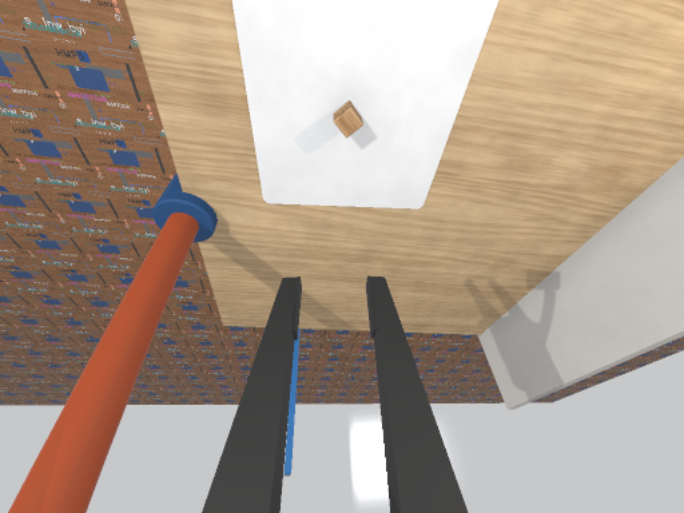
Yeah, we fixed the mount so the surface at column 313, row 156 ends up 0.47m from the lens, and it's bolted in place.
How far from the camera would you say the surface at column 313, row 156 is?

0.47m.

